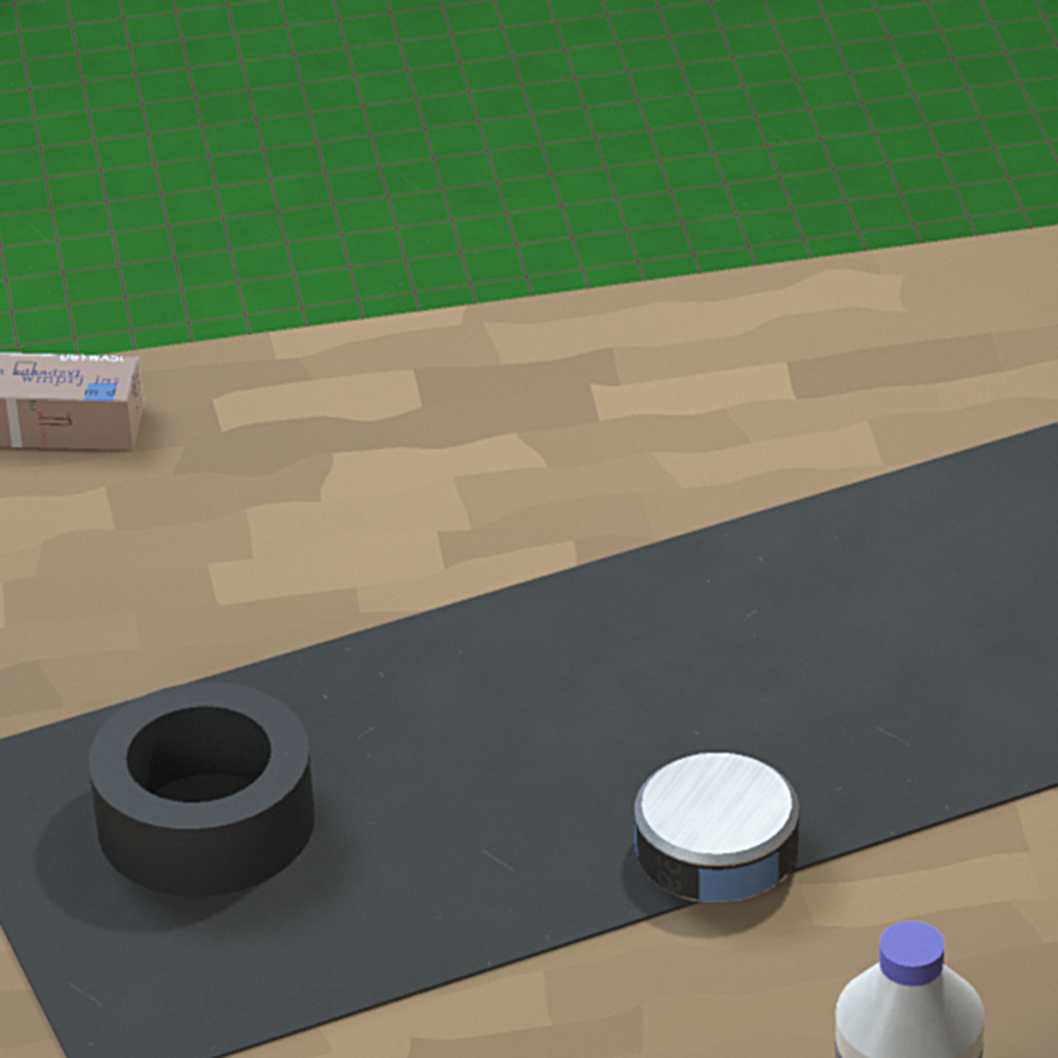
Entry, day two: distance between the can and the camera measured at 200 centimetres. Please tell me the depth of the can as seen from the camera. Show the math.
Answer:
Depth = 200.0 cm (from the question)
So the depth is 200.0 cm.
